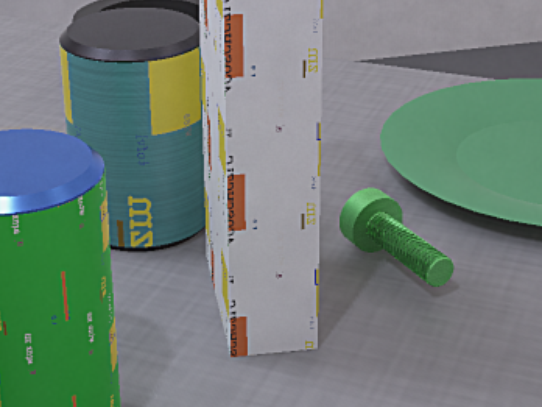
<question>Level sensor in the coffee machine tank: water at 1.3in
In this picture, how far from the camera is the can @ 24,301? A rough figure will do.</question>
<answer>Roughly 16in</answer>
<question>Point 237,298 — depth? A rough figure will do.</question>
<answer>Roughly 20in</answer>
